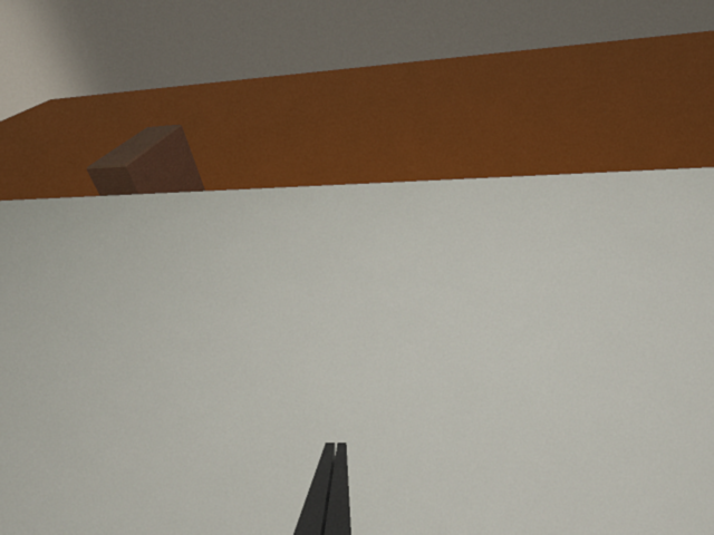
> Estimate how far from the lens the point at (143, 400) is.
0.291 m
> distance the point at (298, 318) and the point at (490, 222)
0.192 m
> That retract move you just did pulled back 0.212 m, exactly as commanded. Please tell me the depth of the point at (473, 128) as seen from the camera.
2.581 m
